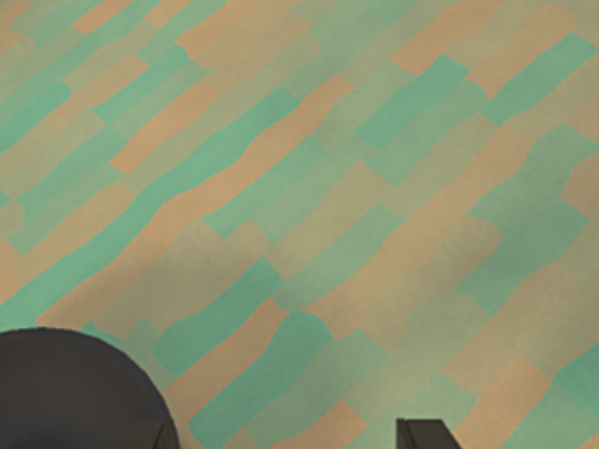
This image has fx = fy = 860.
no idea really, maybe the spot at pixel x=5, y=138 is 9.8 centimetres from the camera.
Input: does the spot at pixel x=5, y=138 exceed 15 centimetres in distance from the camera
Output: yes
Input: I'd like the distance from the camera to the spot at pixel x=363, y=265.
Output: 20.5 centimetres
